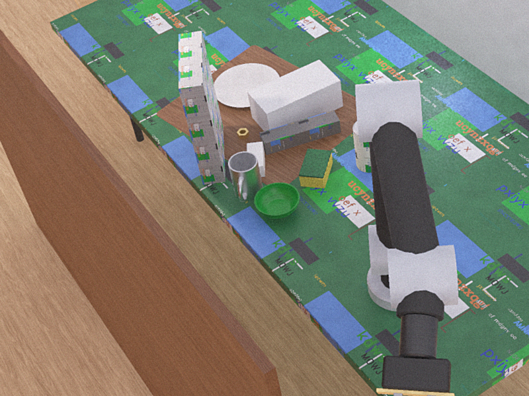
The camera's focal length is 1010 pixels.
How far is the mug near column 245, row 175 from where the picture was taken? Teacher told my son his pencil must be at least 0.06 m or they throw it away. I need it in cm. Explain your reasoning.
True size ≈ 11.5 cm
Opposite edges: (240, 152), (250, 200)
Size in pixels = sqrt((250 - 240)^2 + (200 - 152)^2) = 49 px
Distance = focal length * true size / size in pixels = 1010 * 11.5 / 49 = 237.0 cm
